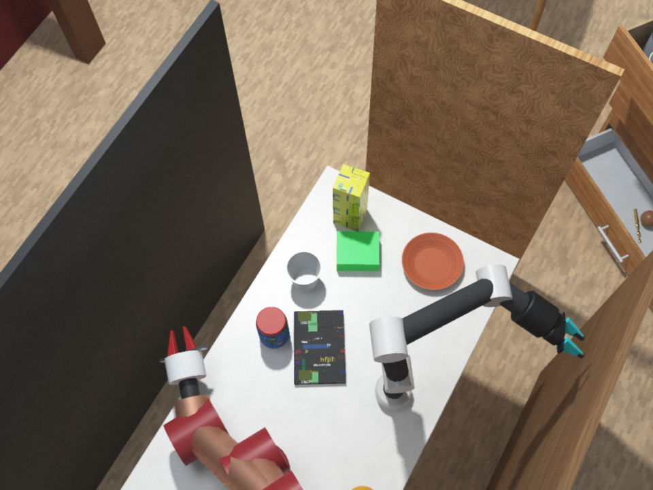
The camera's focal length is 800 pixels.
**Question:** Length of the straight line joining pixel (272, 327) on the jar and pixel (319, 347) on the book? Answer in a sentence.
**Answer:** I get 0.14 meters.

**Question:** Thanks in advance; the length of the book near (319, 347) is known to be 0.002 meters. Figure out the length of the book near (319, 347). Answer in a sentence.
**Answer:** Roughly 0.17 meters. The 0.002 meters figure must have the wrong number or unit.

